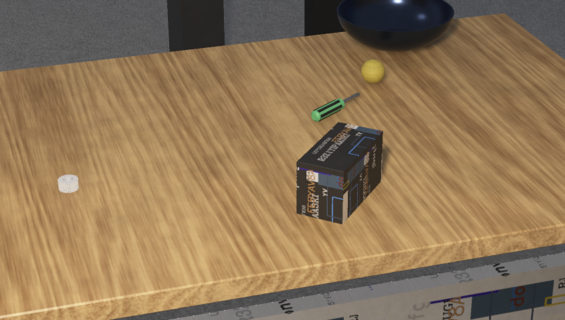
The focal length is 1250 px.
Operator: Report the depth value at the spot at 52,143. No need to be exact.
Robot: Around 6 ft.
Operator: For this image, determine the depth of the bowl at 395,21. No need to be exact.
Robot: Roughly 7 ft.
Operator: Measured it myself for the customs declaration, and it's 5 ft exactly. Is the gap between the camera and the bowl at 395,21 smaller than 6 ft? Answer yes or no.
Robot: Yes
